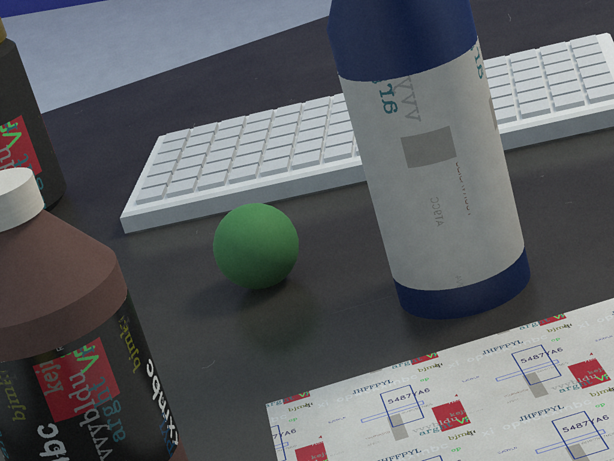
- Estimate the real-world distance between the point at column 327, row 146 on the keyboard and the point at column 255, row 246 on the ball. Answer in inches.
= 6.1
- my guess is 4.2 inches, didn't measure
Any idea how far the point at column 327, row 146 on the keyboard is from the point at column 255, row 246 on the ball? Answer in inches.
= 6.1
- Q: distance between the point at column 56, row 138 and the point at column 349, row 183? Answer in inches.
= 12.7
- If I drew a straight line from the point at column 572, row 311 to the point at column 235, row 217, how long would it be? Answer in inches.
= 7
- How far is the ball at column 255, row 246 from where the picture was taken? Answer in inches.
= 26.5
